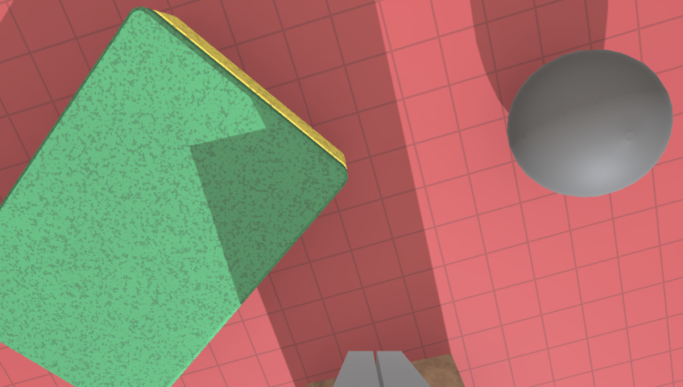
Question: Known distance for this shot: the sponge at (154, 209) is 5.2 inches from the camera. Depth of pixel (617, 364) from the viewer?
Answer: 7.2 inches

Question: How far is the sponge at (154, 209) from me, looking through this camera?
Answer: 5.2 inches

